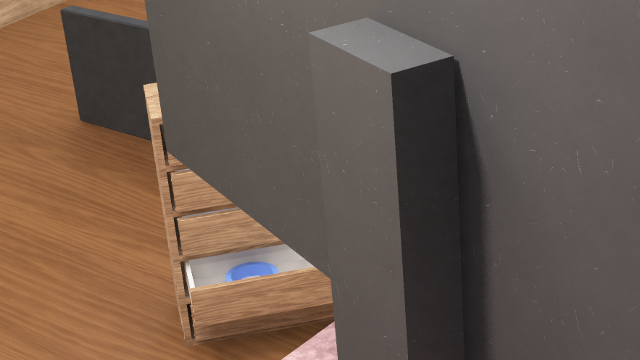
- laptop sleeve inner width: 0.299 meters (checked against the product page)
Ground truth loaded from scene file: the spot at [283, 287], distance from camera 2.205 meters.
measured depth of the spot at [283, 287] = 2.205 meters
